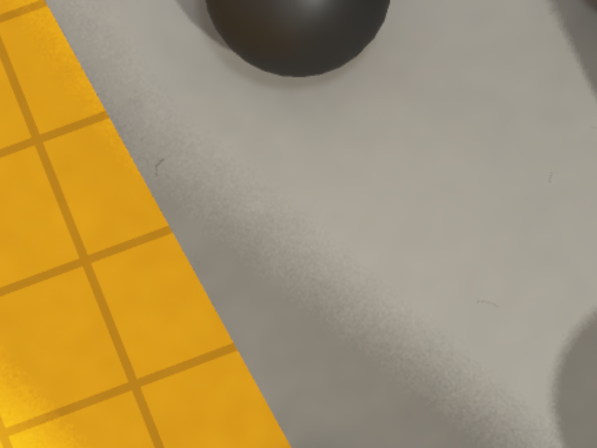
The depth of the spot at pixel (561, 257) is 4.2 feet.
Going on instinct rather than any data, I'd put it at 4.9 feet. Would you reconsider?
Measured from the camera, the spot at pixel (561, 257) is 4.2 feet away.
